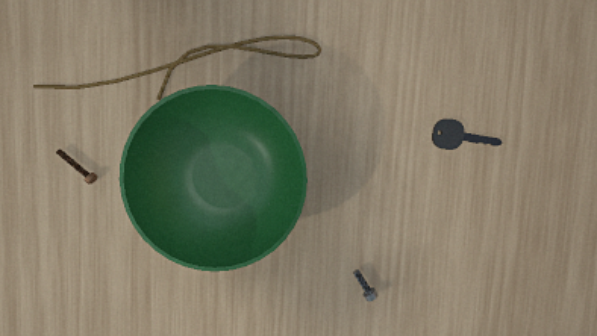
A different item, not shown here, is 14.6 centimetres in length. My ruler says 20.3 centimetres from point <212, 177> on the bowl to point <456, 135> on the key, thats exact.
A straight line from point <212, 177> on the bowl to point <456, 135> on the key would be 20.3 centimetres long.
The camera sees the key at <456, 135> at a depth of 27.7 centimetres.
